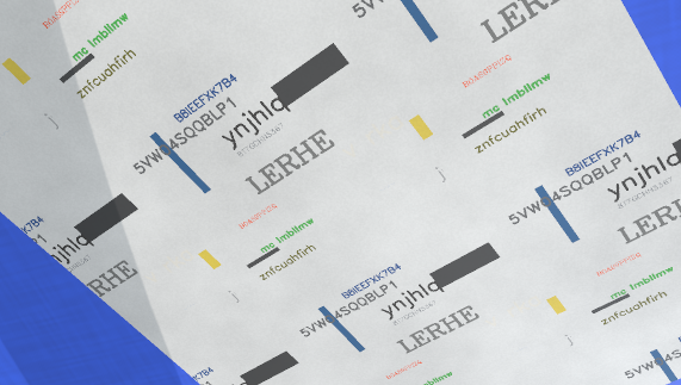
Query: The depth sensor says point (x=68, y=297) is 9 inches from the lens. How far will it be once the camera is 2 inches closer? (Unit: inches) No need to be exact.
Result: 7 inches
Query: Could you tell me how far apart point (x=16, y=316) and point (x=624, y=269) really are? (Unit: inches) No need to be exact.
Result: 7 inches
